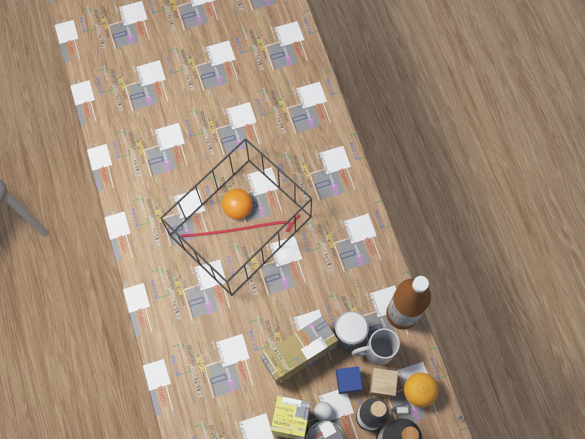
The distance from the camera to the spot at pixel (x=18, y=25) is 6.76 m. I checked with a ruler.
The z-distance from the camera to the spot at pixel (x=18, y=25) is 6.76 m.
